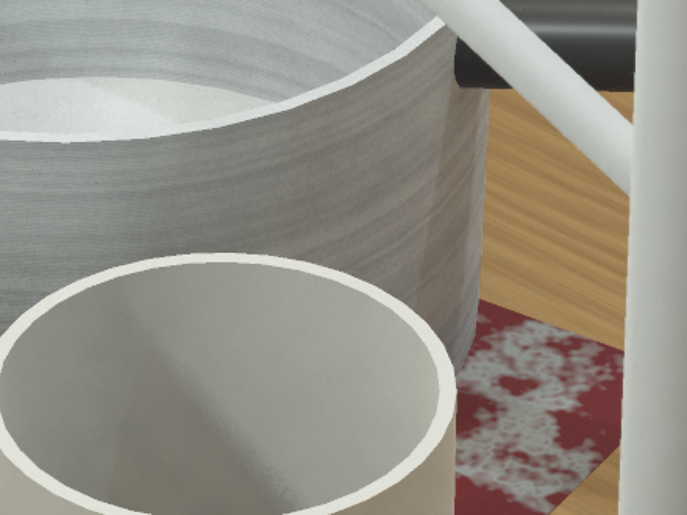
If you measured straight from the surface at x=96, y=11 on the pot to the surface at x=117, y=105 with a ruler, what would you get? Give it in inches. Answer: 0.8 inches.
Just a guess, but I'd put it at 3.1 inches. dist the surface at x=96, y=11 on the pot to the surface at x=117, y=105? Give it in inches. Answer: 0.8 inches.
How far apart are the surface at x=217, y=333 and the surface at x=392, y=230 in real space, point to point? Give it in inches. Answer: 2.8 inches.
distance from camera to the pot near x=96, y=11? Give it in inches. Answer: 51.6 inches.
